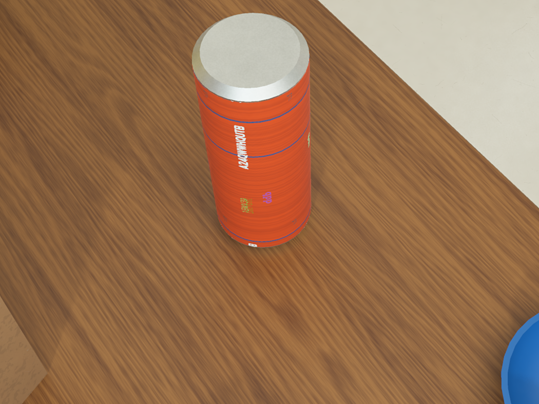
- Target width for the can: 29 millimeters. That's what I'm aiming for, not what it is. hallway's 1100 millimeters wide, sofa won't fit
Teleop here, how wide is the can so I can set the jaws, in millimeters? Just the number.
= 51
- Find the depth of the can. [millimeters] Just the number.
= 420
